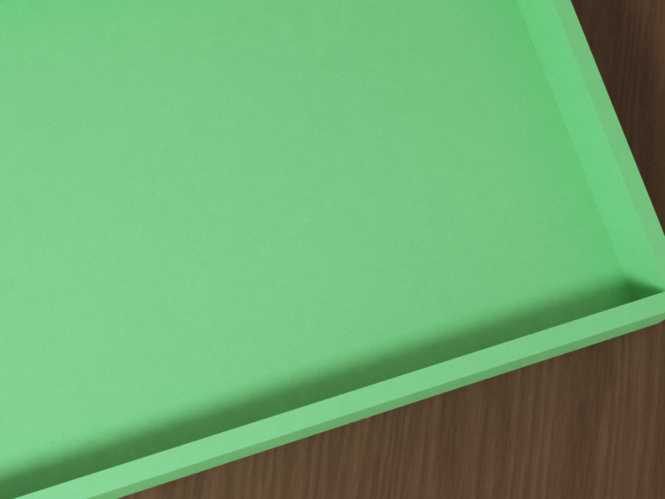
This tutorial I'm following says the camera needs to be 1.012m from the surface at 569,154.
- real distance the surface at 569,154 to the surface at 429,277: 0.079m
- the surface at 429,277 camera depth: 0.673m
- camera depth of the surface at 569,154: 0.702m
